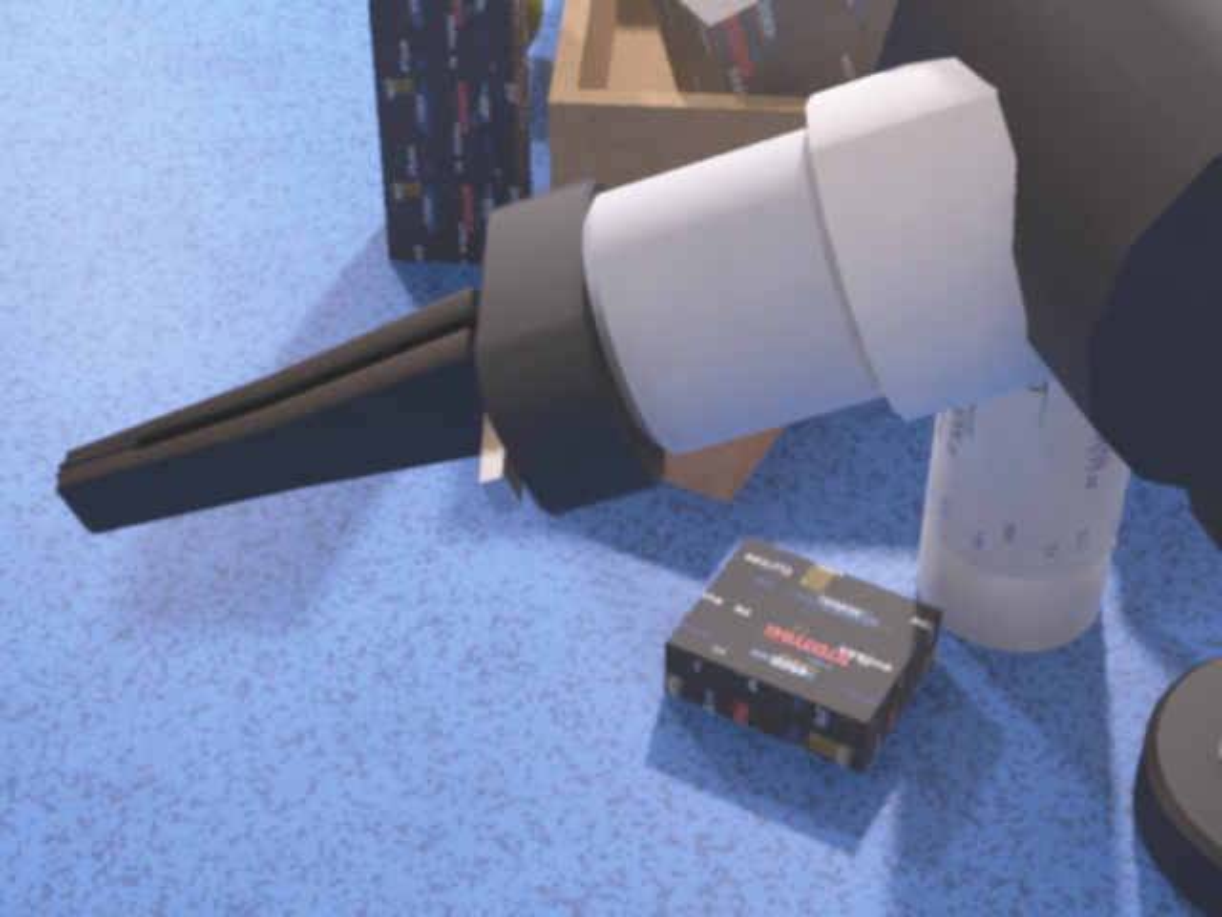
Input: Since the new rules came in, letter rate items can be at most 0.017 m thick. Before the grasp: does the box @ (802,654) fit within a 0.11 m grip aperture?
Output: Yes.
